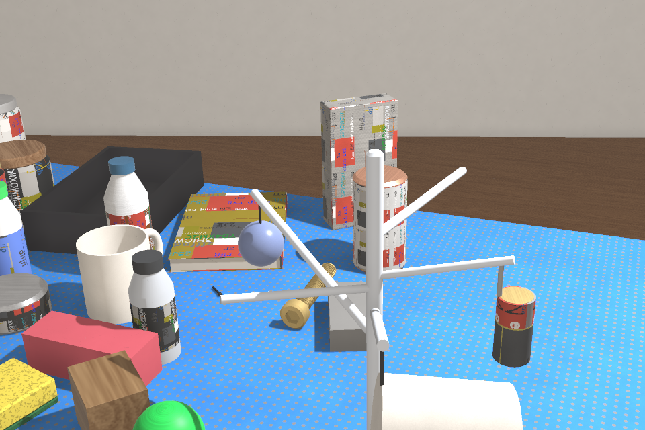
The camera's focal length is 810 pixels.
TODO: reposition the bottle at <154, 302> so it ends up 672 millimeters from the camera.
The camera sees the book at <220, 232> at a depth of 1075 millimeters.
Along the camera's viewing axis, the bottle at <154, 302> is 803 millimeters out.
